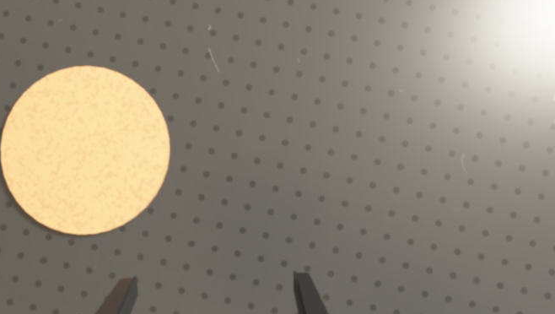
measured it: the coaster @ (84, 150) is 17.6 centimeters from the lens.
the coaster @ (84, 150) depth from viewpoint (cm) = 17.6
